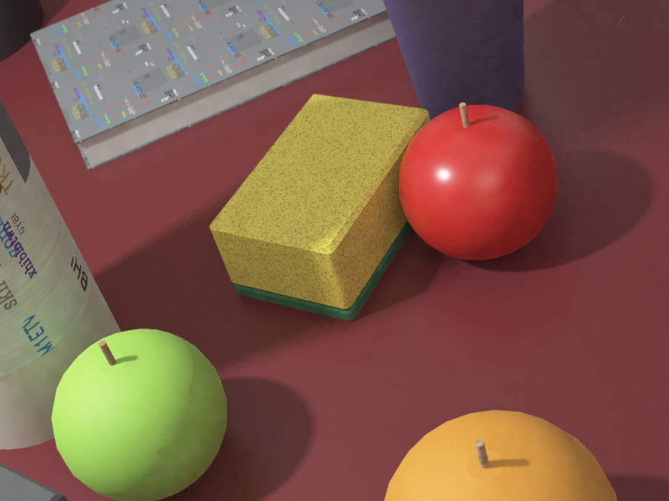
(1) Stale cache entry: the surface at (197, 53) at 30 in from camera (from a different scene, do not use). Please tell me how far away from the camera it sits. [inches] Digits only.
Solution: 23.7
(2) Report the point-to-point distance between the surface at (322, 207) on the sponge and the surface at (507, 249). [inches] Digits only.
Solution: 2.9
